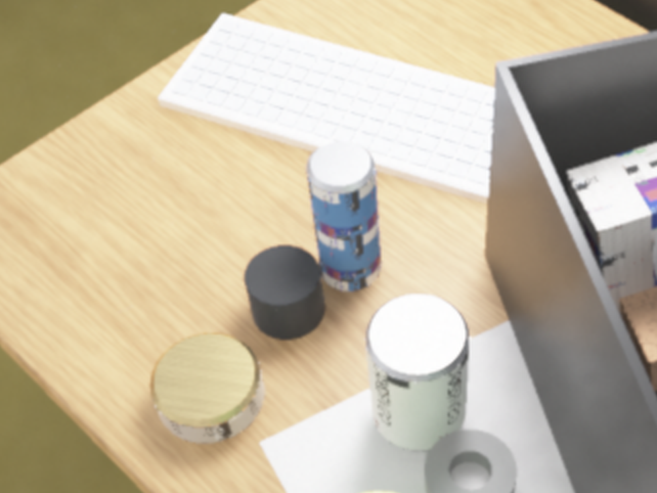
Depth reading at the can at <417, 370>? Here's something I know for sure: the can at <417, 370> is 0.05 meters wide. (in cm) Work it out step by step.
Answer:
Actual span ≈ 5.0 cm (from the question)
Opposite edges: (368, 372), (466, 372)
Span in pixels = 466 - 368 = 98 px
Focal length ≈ 1090 px
Distance from the camera = focal length * actual span / span in pixels = 1090 * 5.0 / 98 = 55.6 cm
